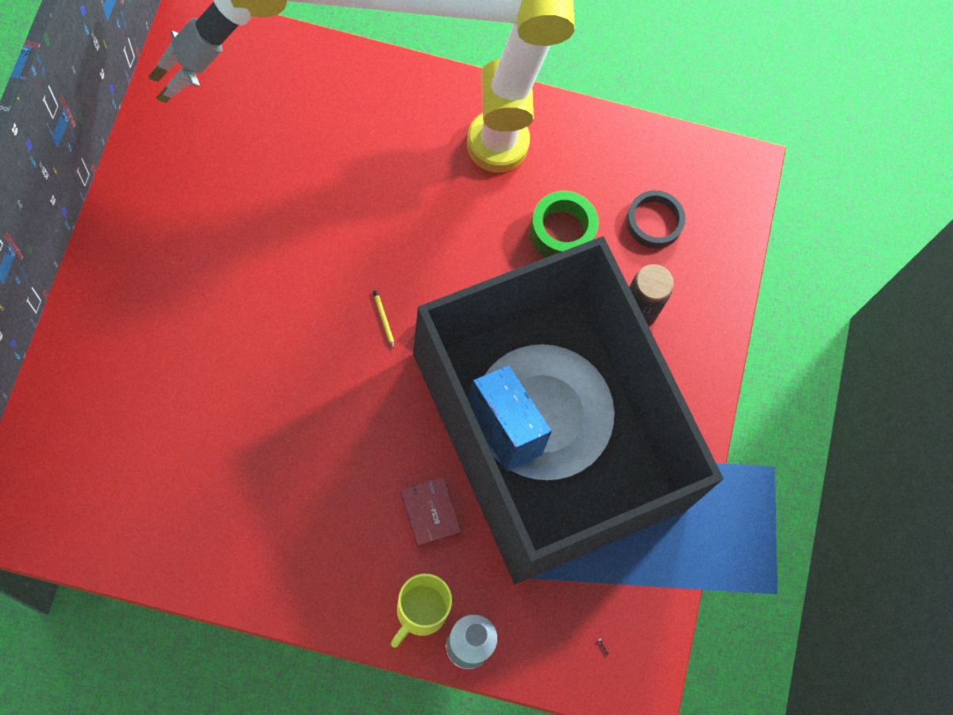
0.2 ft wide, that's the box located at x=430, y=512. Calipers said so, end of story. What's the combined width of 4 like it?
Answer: 0.8 ft.
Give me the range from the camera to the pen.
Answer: 6 ft.
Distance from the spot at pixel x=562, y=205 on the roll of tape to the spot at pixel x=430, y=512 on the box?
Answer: 1.6 ft.
